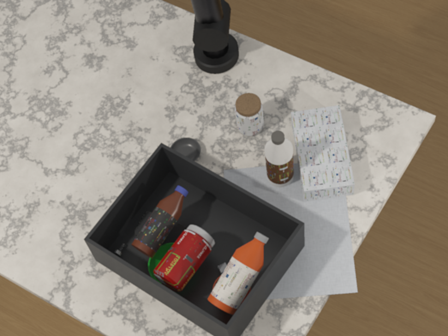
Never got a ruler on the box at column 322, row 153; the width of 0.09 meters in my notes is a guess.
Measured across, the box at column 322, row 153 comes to 0.12 meters.
